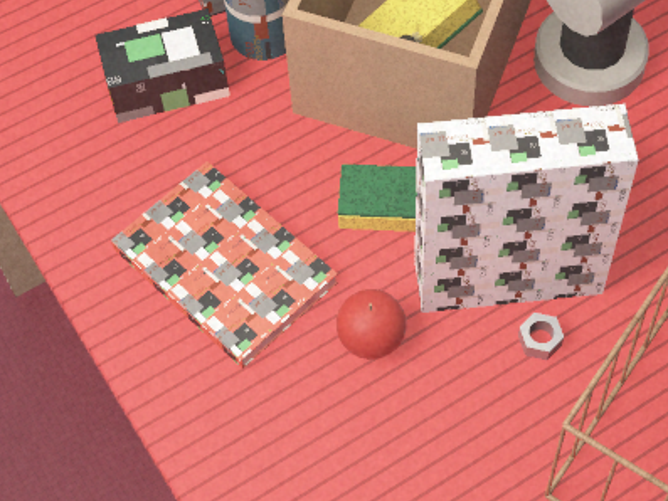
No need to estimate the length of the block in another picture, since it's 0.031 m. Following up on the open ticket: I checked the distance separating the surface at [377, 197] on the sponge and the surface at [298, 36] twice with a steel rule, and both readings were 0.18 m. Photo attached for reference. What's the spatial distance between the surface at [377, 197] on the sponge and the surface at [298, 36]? I get 0.18 m.
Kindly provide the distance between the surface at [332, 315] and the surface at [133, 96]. I get 0.32 m.
